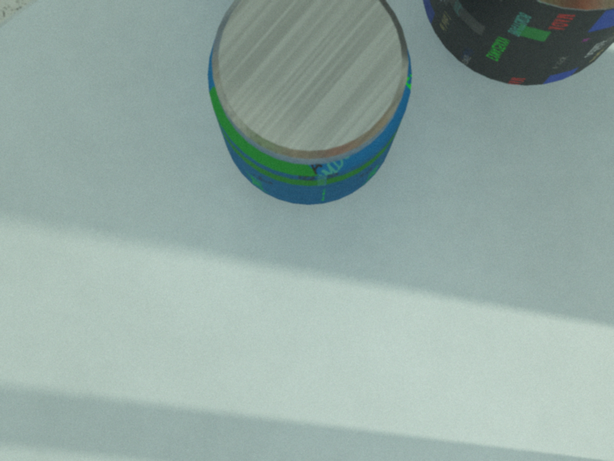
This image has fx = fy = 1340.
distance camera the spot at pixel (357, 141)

The spot at pixel (357, 141) sits 376 mm from the camera.

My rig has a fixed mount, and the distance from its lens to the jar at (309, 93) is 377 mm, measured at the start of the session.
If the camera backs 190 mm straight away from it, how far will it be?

Going by the figure you gave, it's 567 mm.

